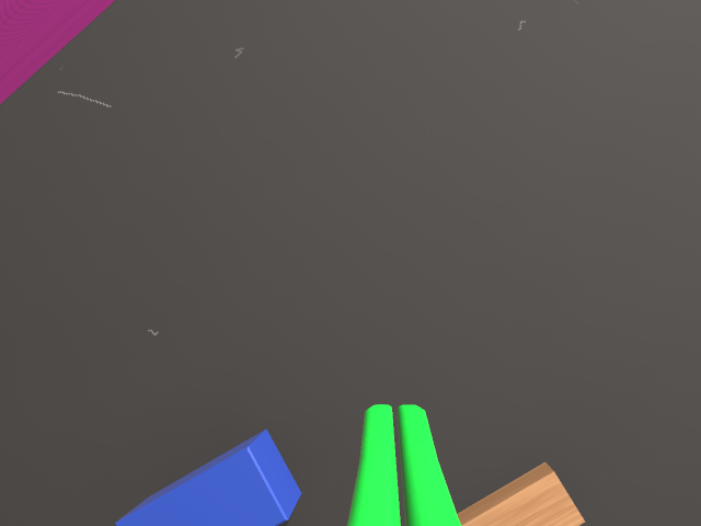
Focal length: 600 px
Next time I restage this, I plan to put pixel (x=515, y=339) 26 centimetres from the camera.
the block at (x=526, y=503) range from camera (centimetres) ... 21.8
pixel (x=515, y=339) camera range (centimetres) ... 23.5
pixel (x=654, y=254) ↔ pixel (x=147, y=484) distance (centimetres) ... 22.2
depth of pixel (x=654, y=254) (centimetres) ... 23.3
